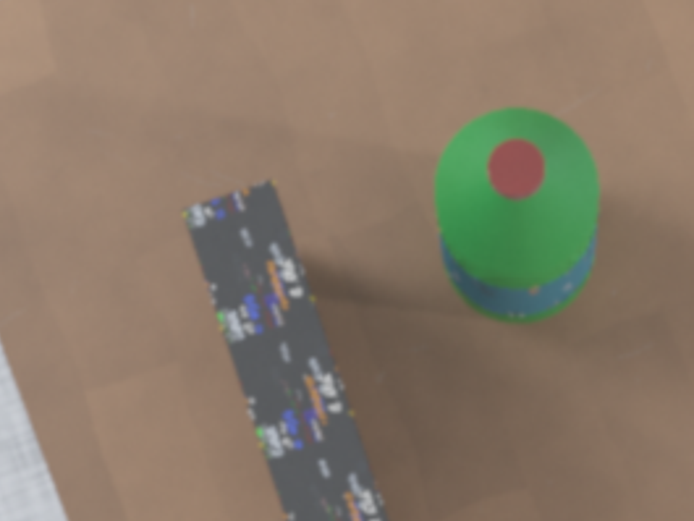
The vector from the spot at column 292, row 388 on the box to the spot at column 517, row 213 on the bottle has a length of 0.15 meters.
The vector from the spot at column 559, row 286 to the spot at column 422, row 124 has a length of 0.18 meters.
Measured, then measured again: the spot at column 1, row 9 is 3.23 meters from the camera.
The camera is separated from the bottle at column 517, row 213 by 2.92 meters.
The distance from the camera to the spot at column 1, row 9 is 3.23 meters.
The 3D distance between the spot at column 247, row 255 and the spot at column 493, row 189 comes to 0.13 meters.
